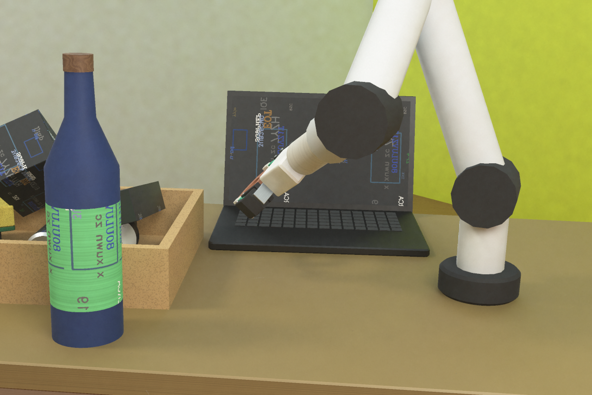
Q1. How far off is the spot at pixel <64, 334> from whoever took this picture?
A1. I'd estimate 83.3 centimetres.

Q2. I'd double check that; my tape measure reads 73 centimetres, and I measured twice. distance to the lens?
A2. It's 73 centimetres away.

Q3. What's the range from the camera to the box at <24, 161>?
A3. Depth: 90.6 centimetres.

